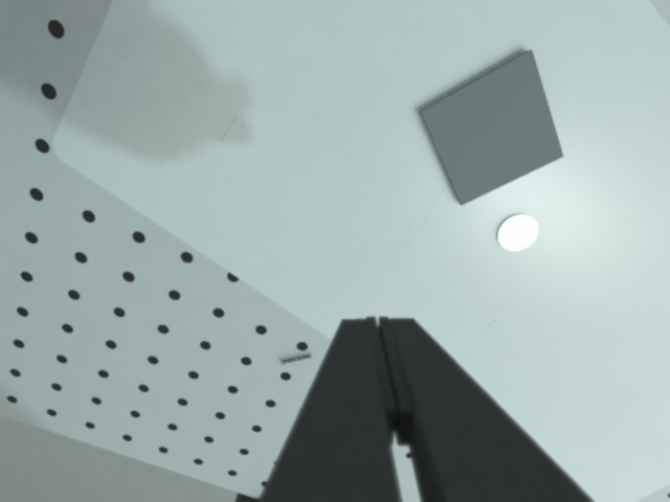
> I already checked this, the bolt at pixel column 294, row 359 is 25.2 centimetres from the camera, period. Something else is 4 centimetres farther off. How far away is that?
29.2 centimetres
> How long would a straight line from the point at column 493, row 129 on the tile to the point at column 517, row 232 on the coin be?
6.4 centimetres
